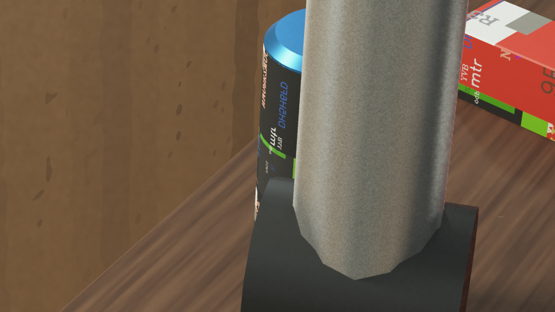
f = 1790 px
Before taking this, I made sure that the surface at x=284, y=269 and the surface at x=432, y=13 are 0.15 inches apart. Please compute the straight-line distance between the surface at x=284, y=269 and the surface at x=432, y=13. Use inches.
About 4.1 inches, going by the photo. Is 0.15 inches a typo?
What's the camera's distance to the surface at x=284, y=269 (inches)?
Around 23 inches
